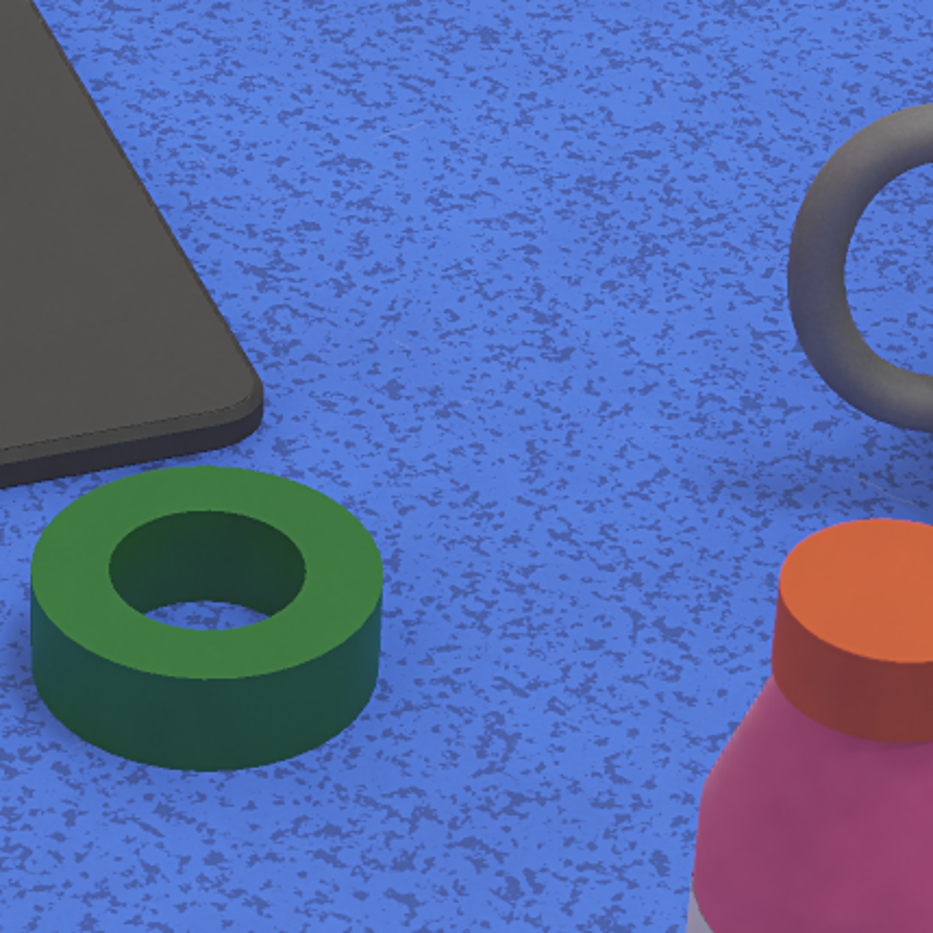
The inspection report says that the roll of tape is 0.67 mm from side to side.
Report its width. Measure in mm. That 0.67 mm doesn't fit this picture. I'd estimate 56 mm.
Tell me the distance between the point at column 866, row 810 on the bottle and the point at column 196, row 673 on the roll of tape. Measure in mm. 175 mm
